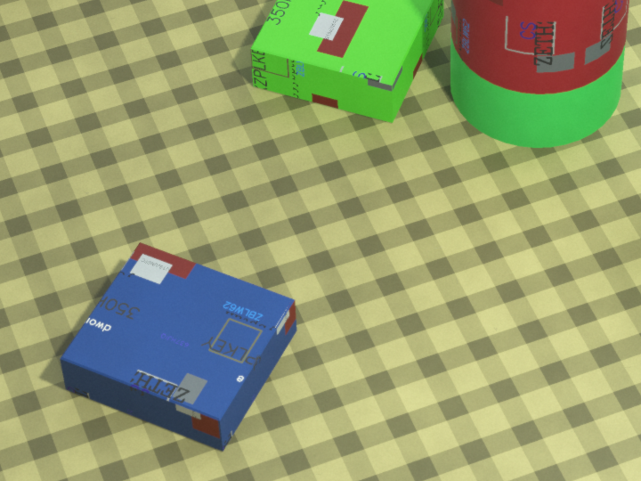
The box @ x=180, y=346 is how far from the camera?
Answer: Around 109.8 centimeters.
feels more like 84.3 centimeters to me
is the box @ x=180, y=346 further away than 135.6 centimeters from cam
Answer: no
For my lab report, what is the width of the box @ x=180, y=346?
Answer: 8.5 centimeters
